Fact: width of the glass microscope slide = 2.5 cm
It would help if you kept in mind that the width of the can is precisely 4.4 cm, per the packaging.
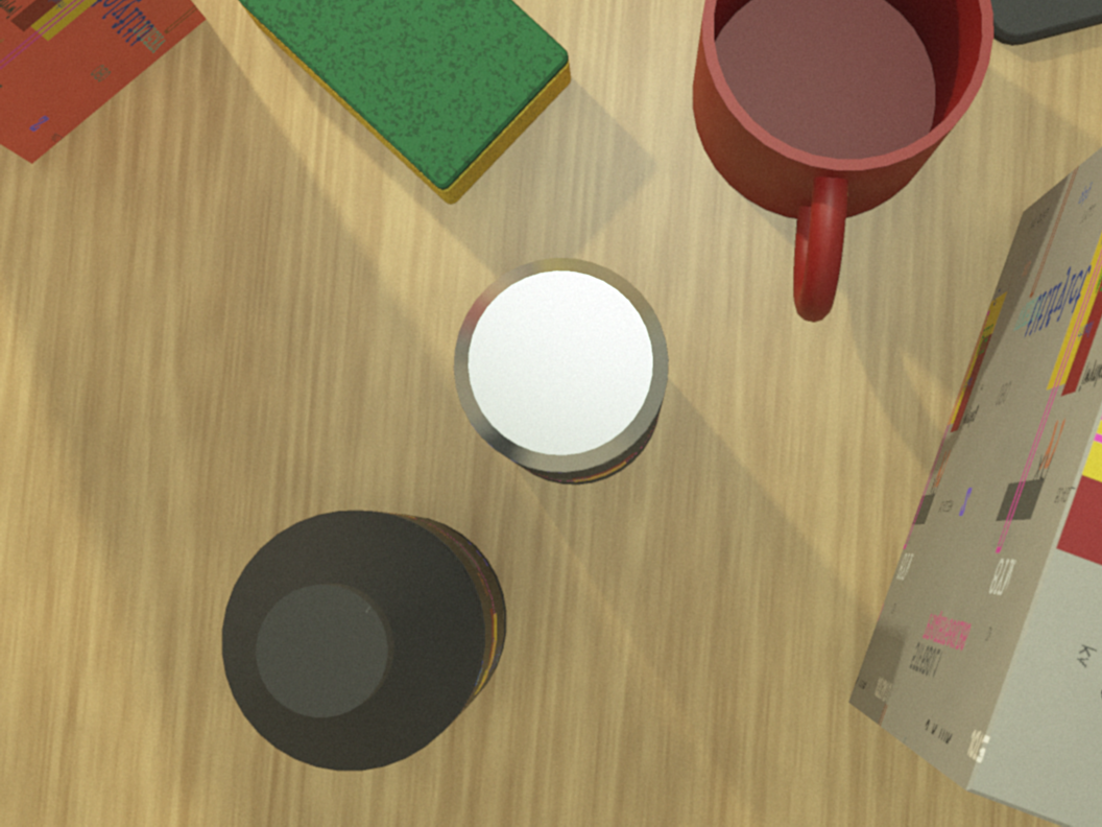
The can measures 4.4 cm across.
